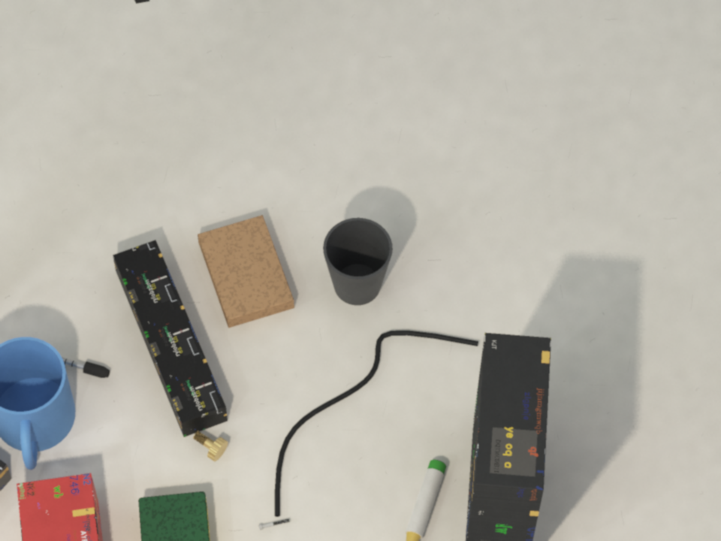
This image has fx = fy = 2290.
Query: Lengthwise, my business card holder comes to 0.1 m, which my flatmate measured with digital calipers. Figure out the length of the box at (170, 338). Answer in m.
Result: 0.21
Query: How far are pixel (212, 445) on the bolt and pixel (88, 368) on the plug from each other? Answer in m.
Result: 0.16
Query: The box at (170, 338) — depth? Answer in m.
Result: 2.3
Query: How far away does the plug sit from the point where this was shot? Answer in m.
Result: 2.31
